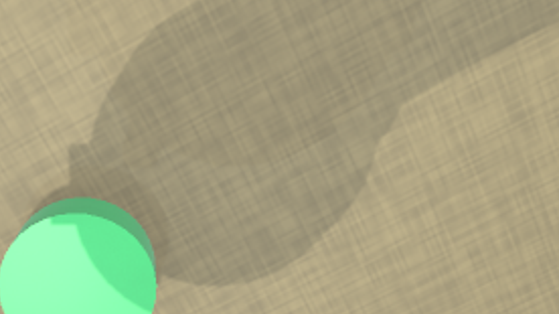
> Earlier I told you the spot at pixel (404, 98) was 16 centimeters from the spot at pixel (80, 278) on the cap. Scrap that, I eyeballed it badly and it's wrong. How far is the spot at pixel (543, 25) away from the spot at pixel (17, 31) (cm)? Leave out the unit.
16
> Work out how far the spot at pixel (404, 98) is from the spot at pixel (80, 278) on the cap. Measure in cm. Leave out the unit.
12
